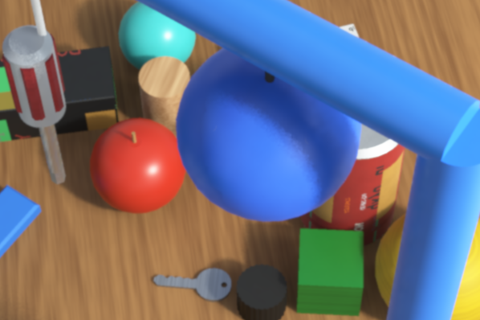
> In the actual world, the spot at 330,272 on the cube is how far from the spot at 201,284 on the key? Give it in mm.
approx. 93 millimetres
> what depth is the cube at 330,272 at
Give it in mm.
approx. 860 millimetres
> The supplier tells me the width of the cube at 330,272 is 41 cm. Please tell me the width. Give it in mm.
That 41 cm doesn't fit this picture. I'd estimate 41 millimetres.
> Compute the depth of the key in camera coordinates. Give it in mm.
approx. 901 millimetres
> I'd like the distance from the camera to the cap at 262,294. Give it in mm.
approx. 869 millimetres
